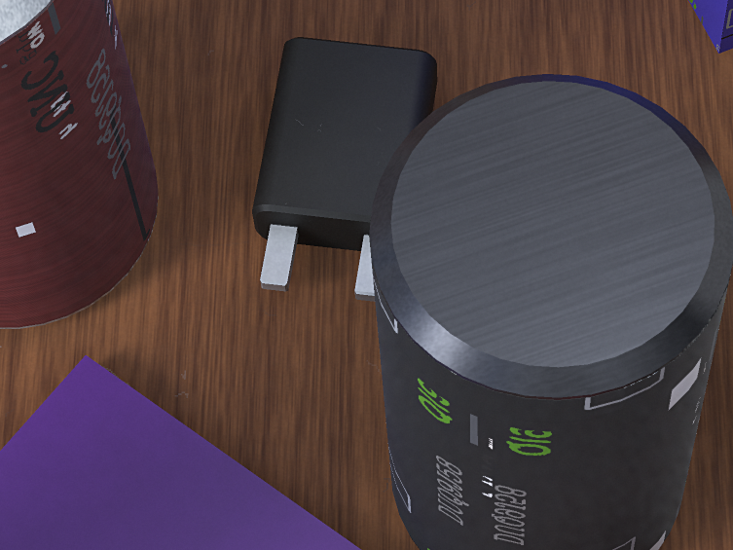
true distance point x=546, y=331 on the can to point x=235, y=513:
133 mm
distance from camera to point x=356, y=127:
545 mm
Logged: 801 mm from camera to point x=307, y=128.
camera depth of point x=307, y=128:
801 mm
